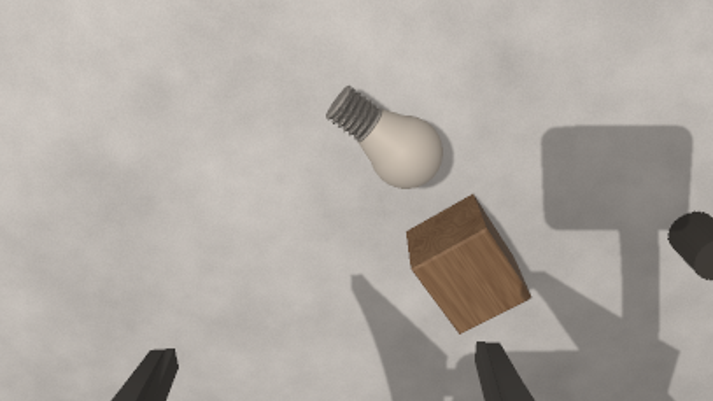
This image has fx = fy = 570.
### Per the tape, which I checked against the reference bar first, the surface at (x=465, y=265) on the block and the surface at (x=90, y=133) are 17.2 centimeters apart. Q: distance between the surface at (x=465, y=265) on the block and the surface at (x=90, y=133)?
17.2 centimeters

